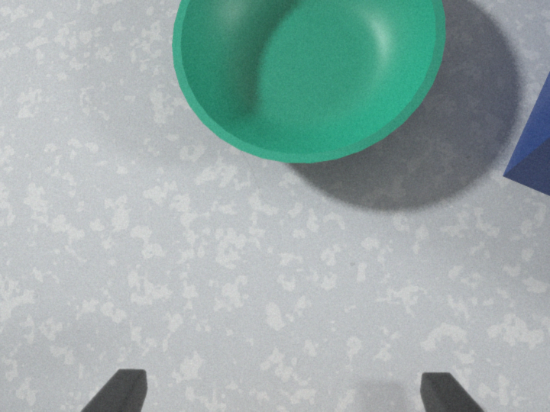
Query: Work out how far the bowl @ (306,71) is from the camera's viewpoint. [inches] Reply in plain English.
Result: The bowl @ (306,71) is at a depth of 7.2 inches.
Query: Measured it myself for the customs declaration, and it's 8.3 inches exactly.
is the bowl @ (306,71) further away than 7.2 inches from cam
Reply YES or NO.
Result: YES
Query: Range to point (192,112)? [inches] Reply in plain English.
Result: The depth of point (192,112) is 8.6 inches.
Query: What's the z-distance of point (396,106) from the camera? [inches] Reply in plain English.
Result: Point (396,106) sits 7.3 inches from the camera.
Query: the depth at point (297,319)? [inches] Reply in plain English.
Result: Relative to the camera, point (297,319) sits at a depth of 7.7 inches.
